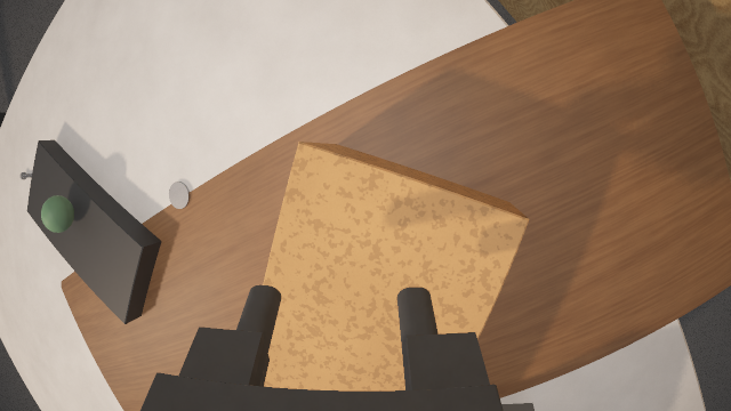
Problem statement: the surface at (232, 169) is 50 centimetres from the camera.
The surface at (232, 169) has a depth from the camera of 50 centimetres.
